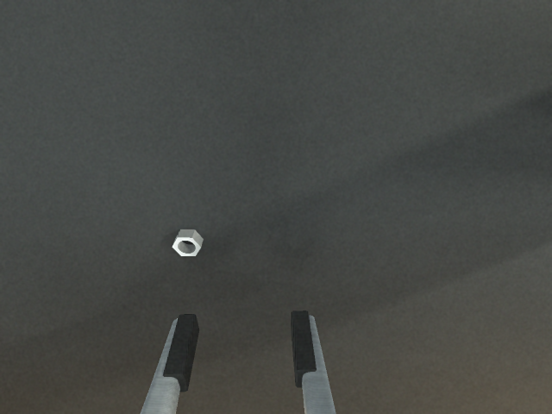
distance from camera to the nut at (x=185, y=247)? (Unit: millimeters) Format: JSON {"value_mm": 124}
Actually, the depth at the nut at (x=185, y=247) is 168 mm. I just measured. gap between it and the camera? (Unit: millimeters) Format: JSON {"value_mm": 168}
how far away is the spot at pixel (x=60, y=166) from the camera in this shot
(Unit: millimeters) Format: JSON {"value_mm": 141}
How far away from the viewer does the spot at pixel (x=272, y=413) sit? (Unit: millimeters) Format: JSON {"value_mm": 301}
